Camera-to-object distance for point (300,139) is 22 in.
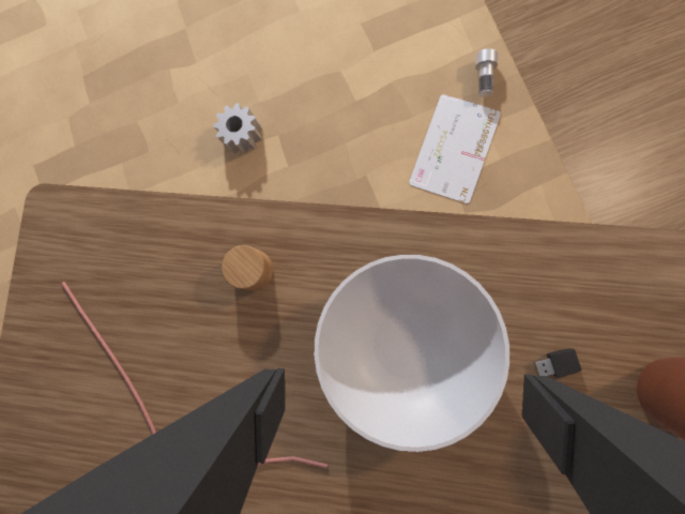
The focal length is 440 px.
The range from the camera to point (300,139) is 22 in.
